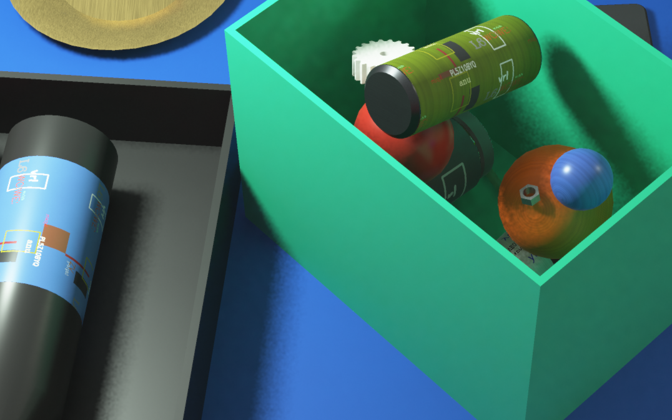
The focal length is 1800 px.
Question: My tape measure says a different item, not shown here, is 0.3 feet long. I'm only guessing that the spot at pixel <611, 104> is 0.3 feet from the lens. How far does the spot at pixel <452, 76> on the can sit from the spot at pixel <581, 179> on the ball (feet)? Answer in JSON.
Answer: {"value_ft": 0.4}

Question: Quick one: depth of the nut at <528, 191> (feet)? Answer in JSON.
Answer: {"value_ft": 4.1}

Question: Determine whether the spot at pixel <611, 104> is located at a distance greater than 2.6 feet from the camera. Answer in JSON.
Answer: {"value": true}

